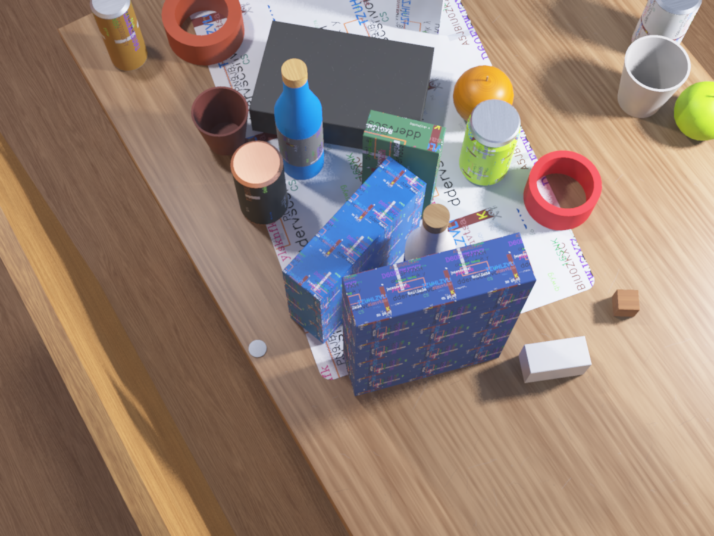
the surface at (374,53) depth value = 139.7 cm.
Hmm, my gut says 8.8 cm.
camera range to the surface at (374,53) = 139.7 cm.
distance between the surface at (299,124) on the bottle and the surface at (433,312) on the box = 34.3 cm.
